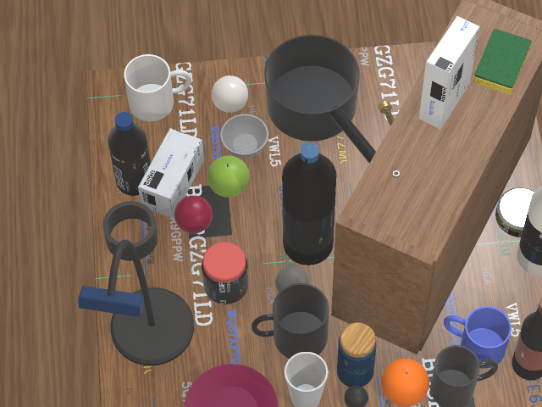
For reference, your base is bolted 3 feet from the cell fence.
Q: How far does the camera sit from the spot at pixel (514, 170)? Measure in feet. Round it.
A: 9 feet
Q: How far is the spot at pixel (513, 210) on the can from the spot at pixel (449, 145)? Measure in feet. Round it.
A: 1 foot
